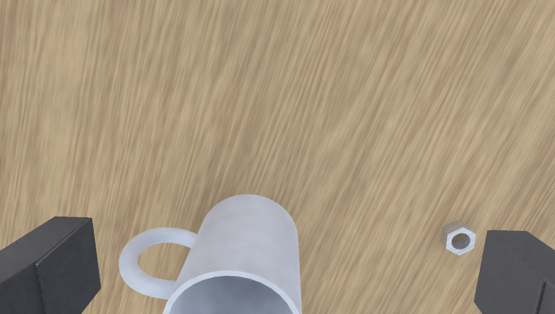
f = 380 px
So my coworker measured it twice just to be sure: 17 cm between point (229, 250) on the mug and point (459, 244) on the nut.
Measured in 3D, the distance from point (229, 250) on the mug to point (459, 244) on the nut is 17 cm.
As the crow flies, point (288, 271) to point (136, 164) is 13 cm.
